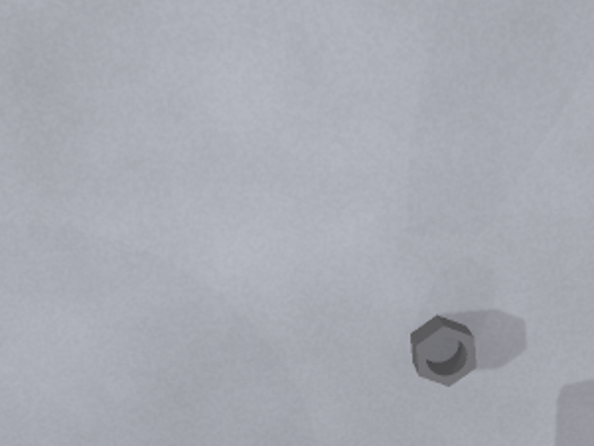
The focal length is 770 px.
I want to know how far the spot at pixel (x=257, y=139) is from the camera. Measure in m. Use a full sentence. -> The spot at pixel (x=257, y=139) has a depth from the camera of 0.121 m.
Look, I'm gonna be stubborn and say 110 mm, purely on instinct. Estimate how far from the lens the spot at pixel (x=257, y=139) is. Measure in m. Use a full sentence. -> The spot at pixel (x=257, y=139) is at a depth of 0.121 m.
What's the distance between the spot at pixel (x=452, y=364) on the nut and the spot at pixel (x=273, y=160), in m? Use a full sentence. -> As the crow flies, the spot at pixel (x=452, y=364) on the nut to the spot at pixel (x=273, y=160) is 0.046 m.
